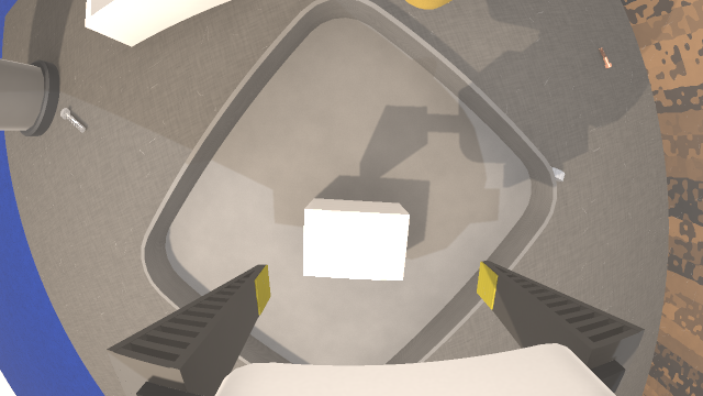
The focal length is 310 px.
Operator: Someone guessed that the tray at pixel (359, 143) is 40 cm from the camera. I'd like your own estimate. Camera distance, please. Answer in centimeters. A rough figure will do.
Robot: 22 cm
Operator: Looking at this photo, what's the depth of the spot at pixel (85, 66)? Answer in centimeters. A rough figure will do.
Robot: 22 cm
